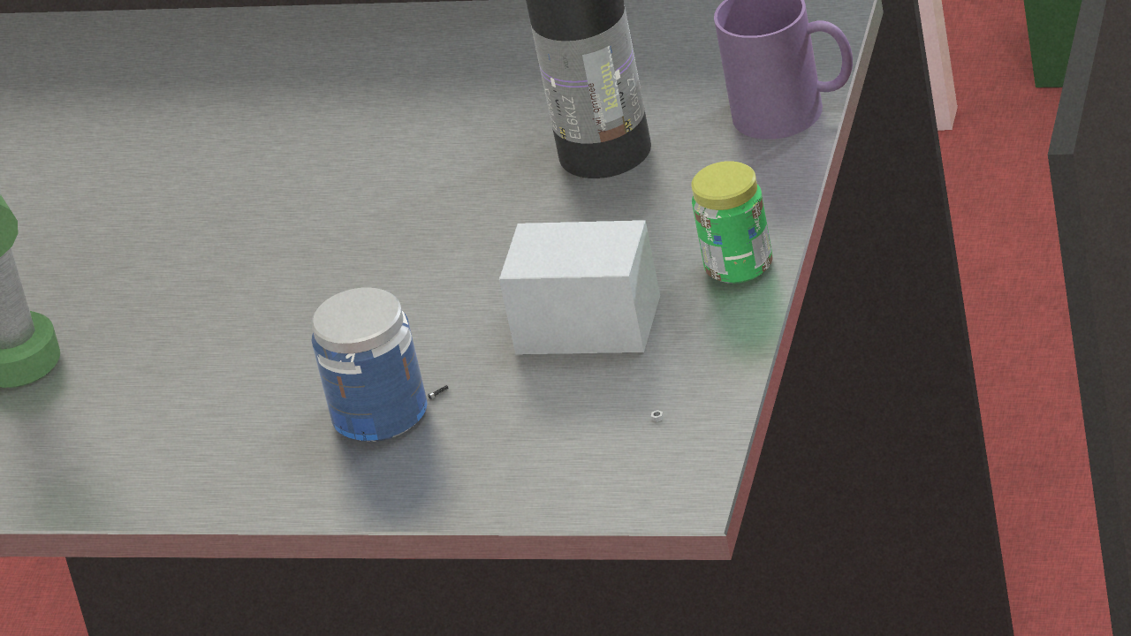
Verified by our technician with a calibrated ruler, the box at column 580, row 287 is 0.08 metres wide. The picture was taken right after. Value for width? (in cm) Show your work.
Physical span ≈ 8.0 cm (your figure)
There's nothing to calculate: the width is 8.0 cm.
